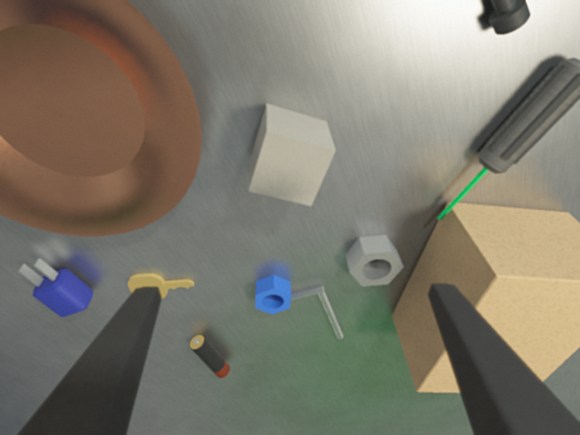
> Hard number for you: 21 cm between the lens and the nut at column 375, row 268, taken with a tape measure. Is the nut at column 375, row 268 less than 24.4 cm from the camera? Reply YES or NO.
YES
